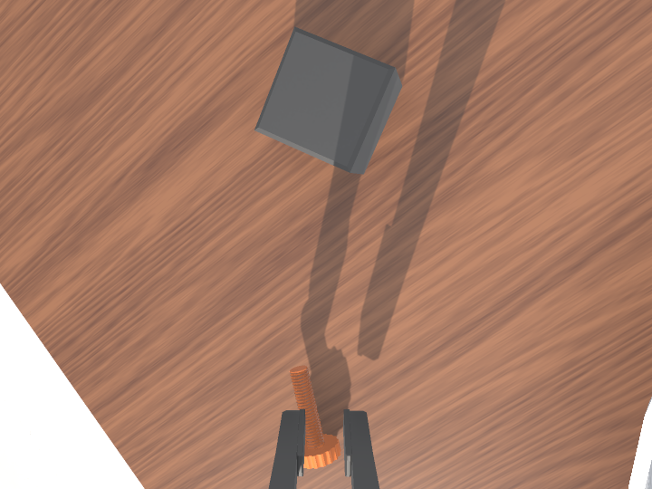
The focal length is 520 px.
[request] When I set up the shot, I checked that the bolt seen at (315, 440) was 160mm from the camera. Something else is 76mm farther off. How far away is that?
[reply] 236mm
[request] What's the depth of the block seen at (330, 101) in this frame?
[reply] 130mm
